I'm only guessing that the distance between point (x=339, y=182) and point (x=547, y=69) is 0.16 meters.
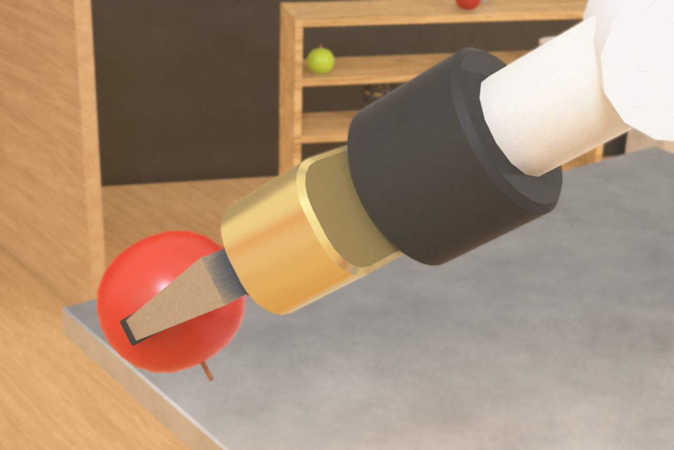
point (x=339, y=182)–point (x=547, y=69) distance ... 0.09 meters
